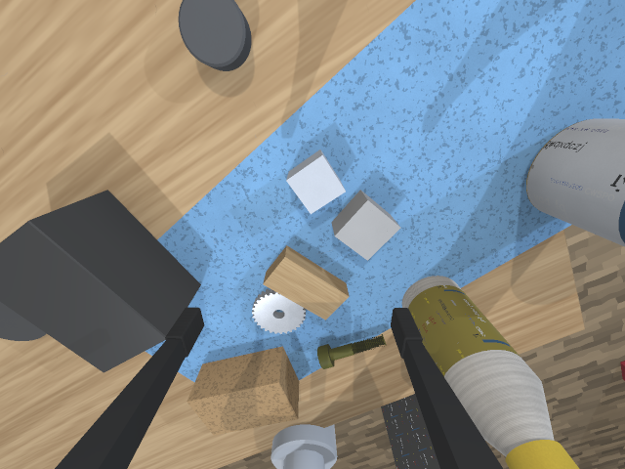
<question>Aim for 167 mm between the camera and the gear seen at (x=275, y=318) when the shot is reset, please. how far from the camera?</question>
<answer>255 mm</answer>
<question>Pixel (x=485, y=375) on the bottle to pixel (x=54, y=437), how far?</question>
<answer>529 mm</answer>
